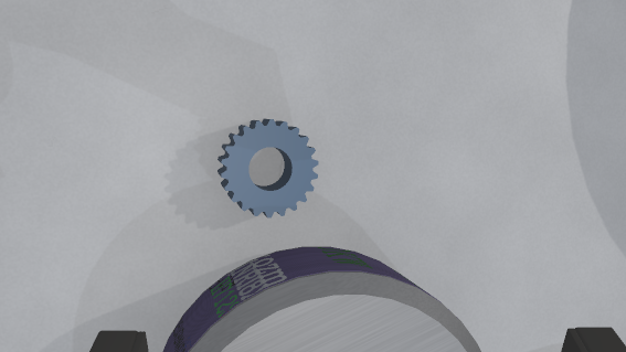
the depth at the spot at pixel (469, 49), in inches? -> Roughly 6.8 inches.
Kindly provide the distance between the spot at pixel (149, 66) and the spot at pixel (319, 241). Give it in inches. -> Roughly 2.6 inches.
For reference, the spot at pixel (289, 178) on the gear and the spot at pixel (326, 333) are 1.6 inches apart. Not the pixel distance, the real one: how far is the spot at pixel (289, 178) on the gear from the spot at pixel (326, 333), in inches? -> 1.6 inches.
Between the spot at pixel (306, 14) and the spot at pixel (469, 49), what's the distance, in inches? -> Roughly 1.9 inches.
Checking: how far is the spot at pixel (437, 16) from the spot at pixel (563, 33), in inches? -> Roughly 1.6 inches.
